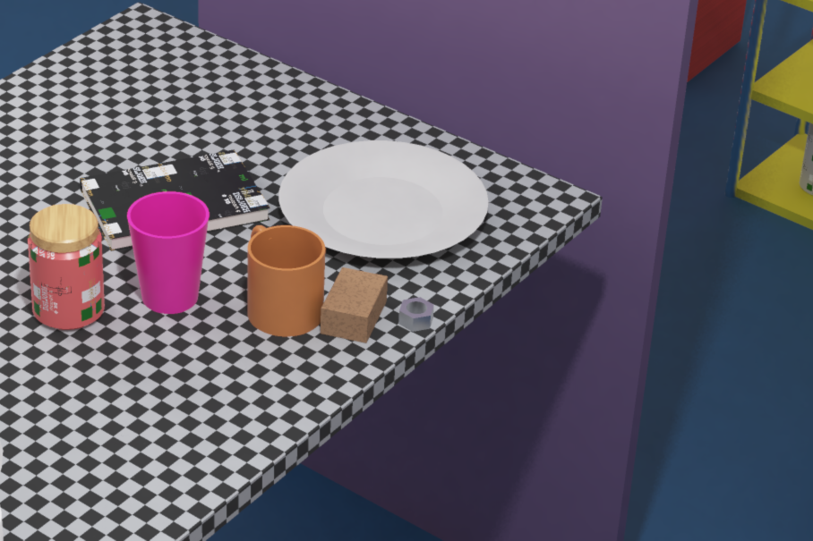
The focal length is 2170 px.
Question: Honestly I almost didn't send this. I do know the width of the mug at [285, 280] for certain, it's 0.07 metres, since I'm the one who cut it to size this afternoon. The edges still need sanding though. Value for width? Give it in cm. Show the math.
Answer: Physical size ≈ 7.0 cm (your figure)
There's nothing to calculate: the width is 7.0 cm.
